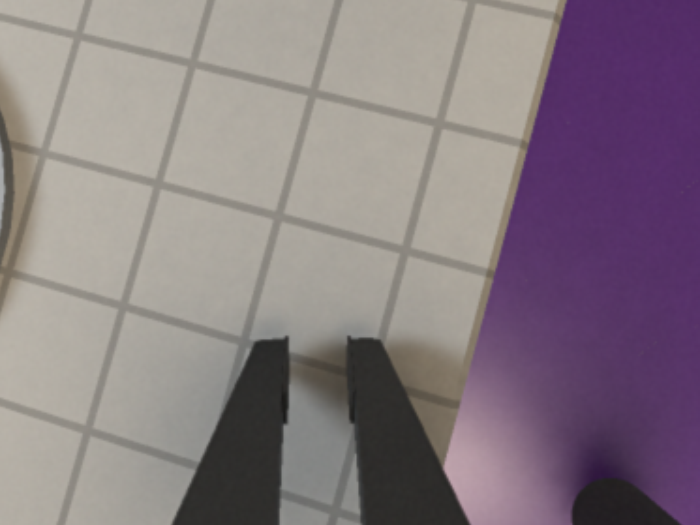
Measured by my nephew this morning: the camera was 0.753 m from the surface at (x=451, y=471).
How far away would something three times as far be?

That comes to 2.259 m.

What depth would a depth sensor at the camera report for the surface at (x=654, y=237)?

Depth: 0.746 m.

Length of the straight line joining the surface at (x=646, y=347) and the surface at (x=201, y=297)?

It comes to 0.715 m.

